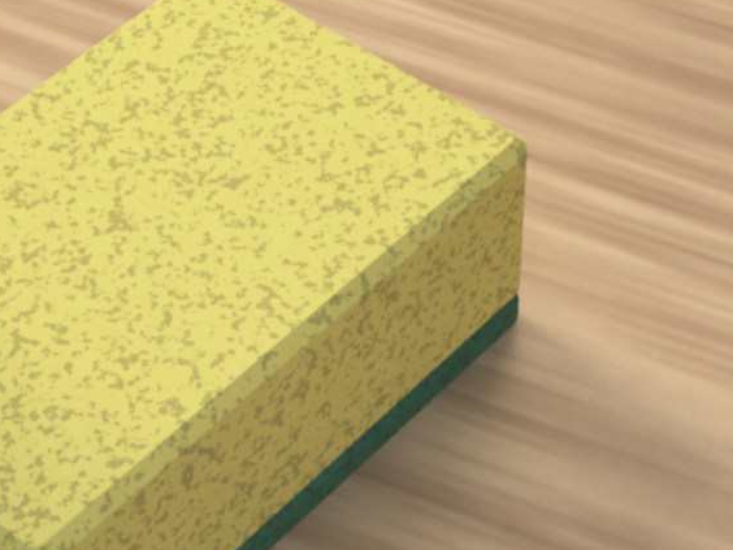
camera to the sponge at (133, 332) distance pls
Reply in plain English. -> The sponge at (133, 332) has a depth from the camera of 29.8 centimeters.
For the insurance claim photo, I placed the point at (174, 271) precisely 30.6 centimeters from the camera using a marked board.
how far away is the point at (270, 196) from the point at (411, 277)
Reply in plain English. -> Going straight from the point at (411, 277) to the point at (270, 196) covers 2.3 centimeters.
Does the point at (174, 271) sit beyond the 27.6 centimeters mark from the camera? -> yep
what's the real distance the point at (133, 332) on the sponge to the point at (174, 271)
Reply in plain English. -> A string stretched from the point at (133, 332) on the sponge to the point at (174, 271) would measure 1.2 centimeters.
